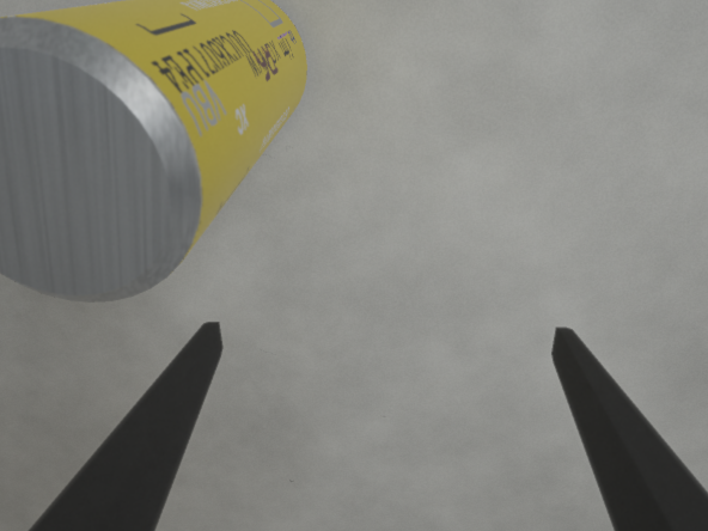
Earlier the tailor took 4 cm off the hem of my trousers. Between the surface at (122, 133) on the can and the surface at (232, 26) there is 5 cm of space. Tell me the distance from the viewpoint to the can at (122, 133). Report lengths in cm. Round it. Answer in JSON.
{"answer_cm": 7}
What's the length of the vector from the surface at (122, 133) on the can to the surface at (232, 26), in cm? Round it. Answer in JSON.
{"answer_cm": 5}
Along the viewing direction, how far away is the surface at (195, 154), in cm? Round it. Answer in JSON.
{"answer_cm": 8}
